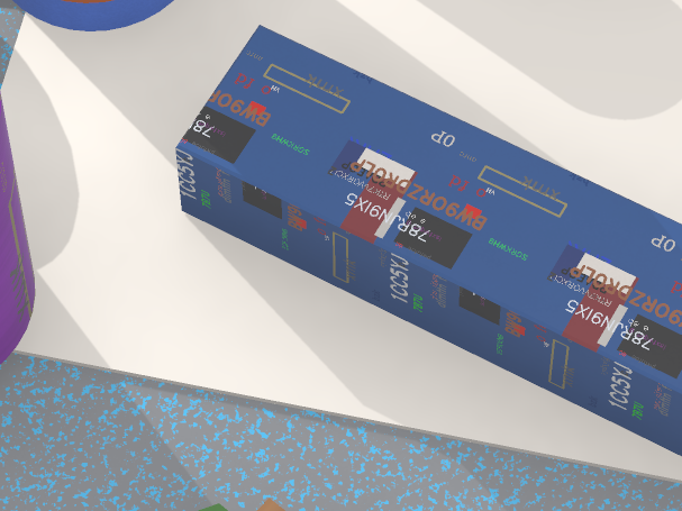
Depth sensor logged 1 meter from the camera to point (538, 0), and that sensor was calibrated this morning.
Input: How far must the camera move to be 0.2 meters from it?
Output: 0.8 meters
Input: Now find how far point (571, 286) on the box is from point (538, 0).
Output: 0.125 meters
